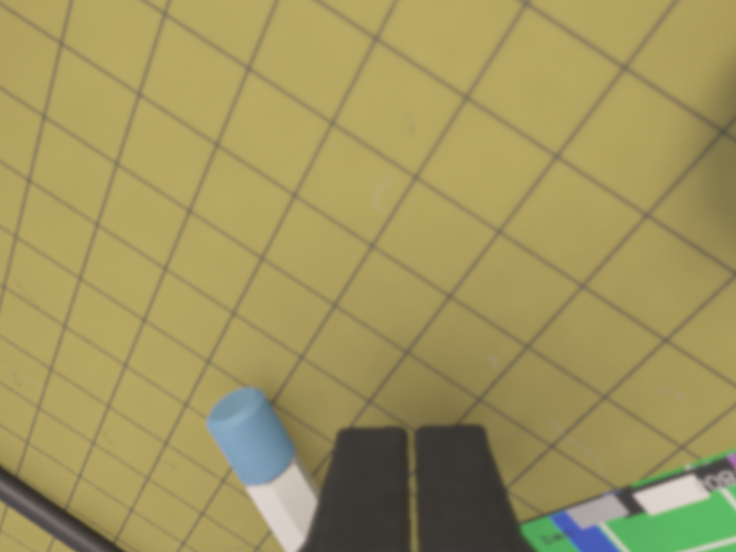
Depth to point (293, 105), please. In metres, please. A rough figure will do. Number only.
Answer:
0.09
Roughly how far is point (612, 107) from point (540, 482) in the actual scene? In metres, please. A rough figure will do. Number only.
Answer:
0.06
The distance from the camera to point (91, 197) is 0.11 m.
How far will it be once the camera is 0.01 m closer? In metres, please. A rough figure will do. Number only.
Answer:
0.1
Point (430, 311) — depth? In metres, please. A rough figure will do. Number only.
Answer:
0.1
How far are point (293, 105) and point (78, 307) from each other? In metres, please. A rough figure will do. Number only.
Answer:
0.06
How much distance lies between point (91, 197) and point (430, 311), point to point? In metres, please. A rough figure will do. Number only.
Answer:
0.05
